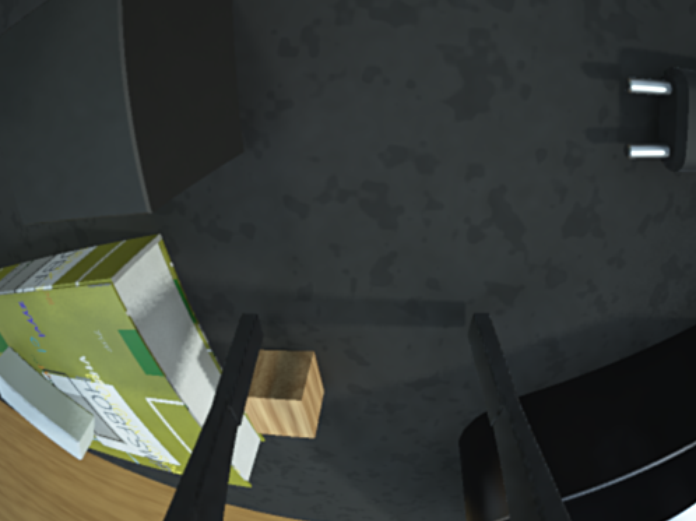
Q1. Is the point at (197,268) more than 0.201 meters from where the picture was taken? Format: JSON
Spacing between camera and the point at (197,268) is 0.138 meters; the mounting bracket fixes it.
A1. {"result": false}

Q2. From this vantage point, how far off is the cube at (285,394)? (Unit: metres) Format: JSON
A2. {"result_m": 0.133}

